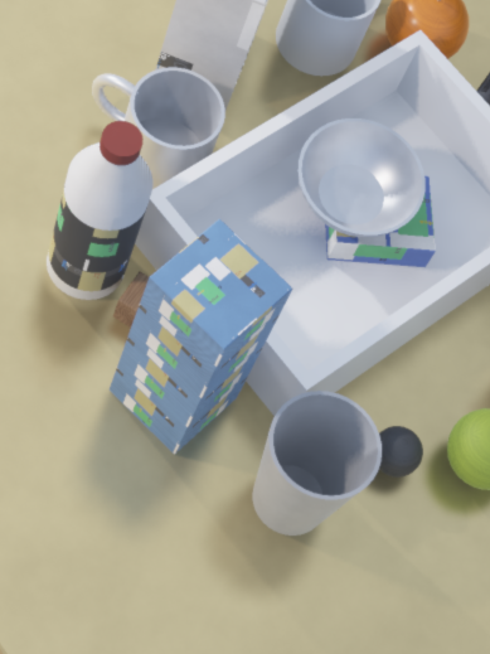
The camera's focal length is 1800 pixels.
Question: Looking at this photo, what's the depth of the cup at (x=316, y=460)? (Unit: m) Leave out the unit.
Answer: 1.4

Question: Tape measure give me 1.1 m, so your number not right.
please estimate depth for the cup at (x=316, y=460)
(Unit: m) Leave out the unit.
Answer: 1.1

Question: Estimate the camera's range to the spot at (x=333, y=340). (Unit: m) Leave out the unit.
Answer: 1.2

